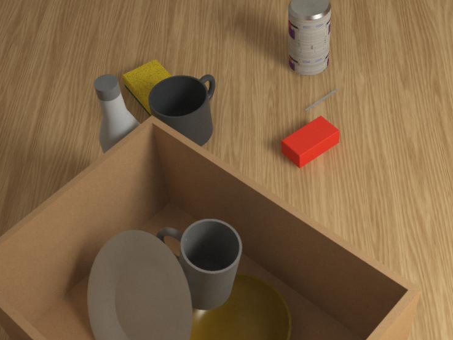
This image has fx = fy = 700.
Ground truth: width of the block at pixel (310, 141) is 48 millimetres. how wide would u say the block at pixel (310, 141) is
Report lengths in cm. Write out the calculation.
Real size = 4.8 cm, as given
Answer: 4.8 cm
